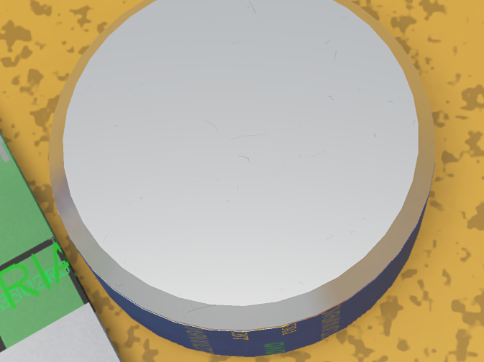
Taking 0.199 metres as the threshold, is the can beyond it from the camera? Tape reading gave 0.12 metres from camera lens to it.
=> No.
